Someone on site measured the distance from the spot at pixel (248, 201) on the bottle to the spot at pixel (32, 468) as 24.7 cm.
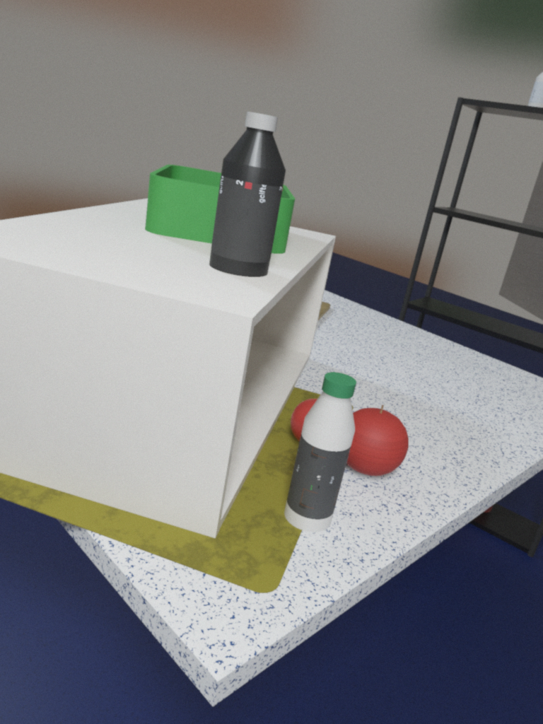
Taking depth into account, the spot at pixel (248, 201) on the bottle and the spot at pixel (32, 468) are 24.7 cm apart.
